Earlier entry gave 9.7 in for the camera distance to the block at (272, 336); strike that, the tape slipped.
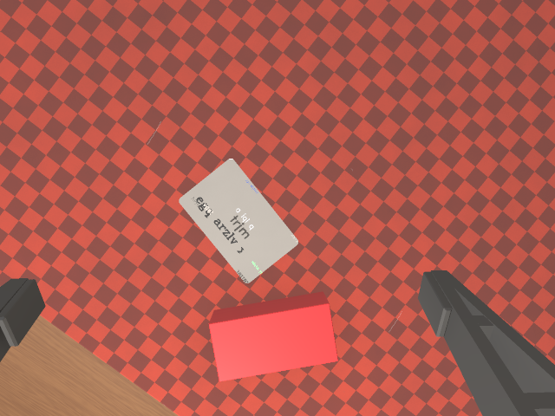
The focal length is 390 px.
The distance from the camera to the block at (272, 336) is 11.2 in.
